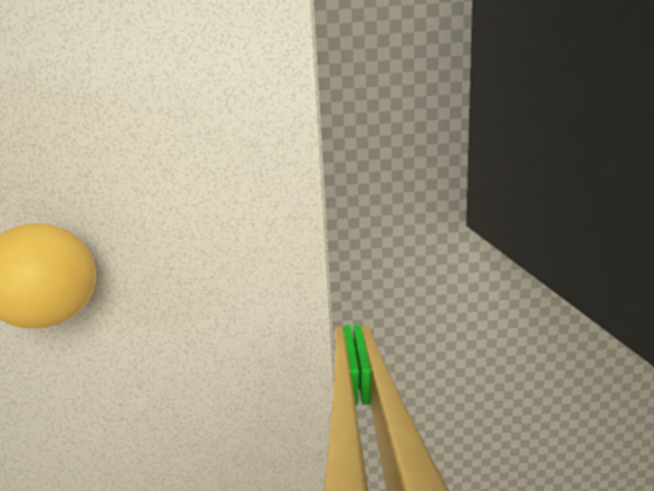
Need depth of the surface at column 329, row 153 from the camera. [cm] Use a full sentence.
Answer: Along the camera's viewing axis, the surface at column 329, row 153 is 109.4 centimetres out.
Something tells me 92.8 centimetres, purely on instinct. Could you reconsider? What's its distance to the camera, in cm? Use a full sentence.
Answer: The range from the camera to the surface at column 329, row 153 is 109.4 centimetres.
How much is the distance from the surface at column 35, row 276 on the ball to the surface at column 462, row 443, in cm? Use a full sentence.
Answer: Between the surface at column 35, row 276 on the ball and the surface at column 462, row 443, the distance is 131.2 centimetres.
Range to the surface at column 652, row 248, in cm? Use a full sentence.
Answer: The depth of the surface at column 652, row 248 is 52.8 centimetres.
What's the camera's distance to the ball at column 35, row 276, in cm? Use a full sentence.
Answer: The ball at column 35, row 276 has a depth from the camera of 23.5 centimetres.
